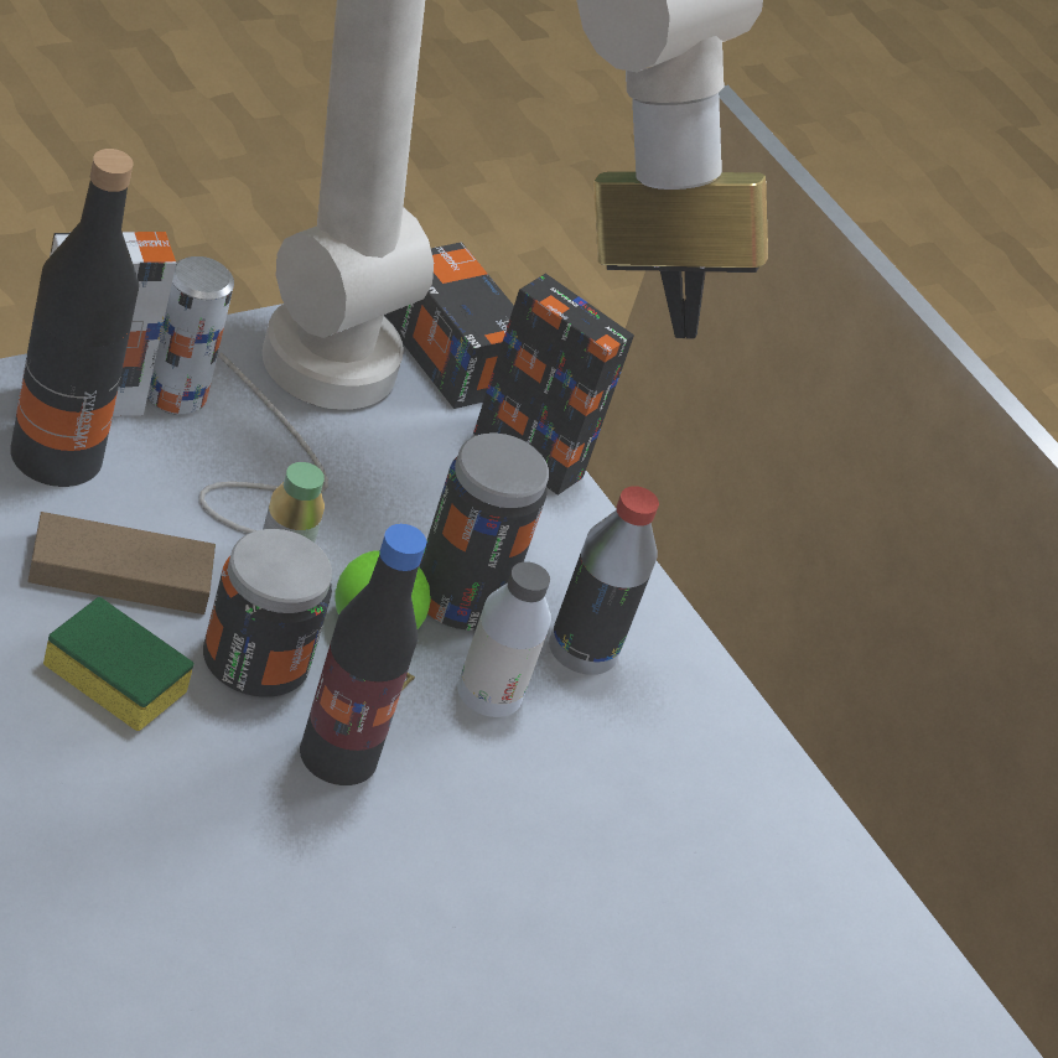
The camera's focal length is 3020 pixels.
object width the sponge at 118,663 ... 7 cm
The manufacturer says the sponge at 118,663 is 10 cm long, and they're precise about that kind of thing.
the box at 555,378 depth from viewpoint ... 242 cm
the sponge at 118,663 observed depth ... 221 cm
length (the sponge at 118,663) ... 10 cm
